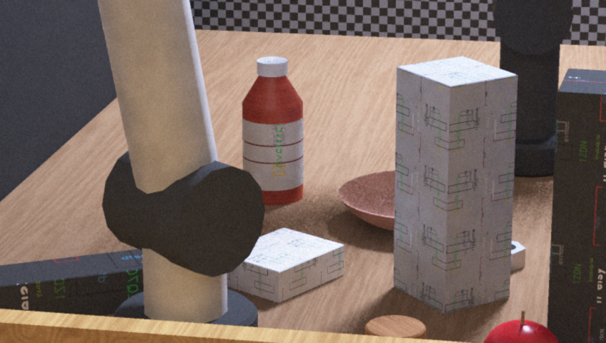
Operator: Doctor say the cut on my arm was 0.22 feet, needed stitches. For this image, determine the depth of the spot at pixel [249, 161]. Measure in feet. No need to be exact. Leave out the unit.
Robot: 6
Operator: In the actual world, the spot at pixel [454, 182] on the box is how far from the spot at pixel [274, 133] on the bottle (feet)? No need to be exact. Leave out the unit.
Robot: 1
